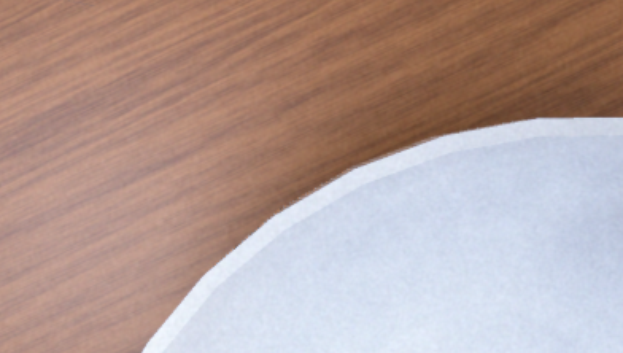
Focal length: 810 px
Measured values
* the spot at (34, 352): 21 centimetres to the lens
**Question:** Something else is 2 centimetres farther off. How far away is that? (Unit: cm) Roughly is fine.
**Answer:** 23

